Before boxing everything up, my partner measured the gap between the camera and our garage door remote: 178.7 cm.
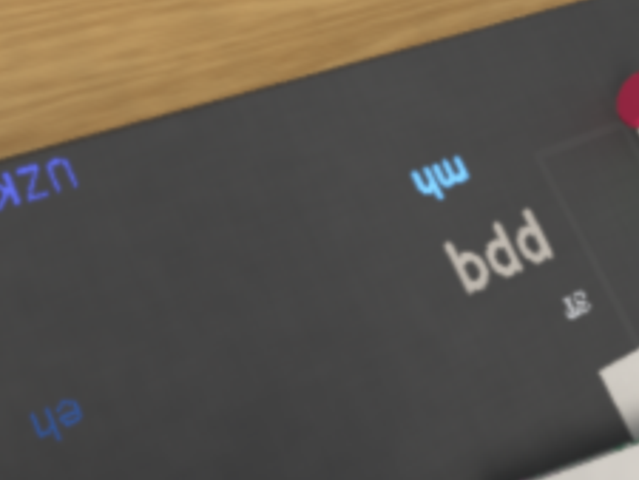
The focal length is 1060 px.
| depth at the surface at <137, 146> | 22.8 cm |
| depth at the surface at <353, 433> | 22.9 cm |
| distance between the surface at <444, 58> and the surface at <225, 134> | 7.1 cm |
